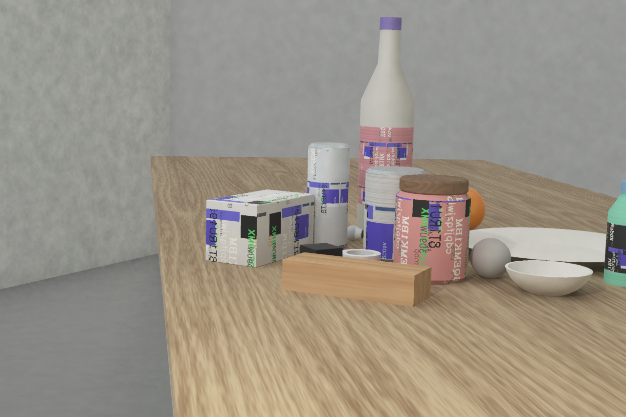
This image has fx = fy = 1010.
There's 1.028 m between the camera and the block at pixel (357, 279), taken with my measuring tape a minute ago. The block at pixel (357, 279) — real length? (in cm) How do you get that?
Distance ≈ 102.8 cm (from the question)
Opposite edges: (282, 270), (430, 288)
Apparent size = √((430 - 282)² + (288 - 270)²) = 149 px
True size = distance · apparent size / focal length = 102.8 · 149 / 1010 = 15.2 cm
